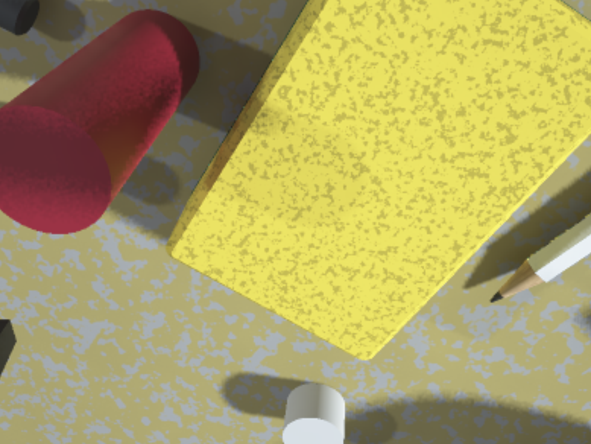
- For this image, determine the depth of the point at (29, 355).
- 21.8 centimeters or so.
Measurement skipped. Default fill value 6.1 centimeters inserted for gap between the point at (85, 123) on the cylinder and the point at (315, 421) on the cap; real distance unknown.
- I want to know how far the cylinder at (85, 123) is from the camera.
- I'd say 10 centimeters.
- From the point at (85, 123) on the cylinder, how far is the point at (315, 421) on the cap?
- Around 13.3 centimeters.
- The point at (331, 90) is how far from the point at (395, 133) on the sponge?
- Looks like 1.6 centimeters.
